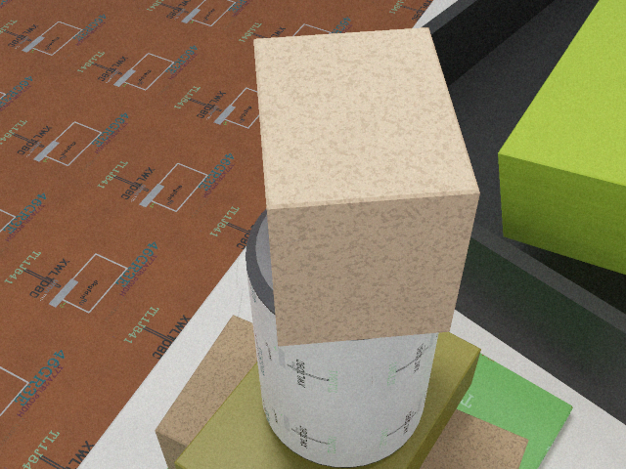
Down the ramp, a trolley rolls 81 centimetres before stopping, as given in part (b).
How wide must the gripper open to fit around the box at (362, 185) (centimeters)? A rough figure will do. Approximately 6 centimetres.
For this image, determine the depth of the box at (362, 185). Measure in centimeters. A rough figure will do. Estimated at 21 centimetres.
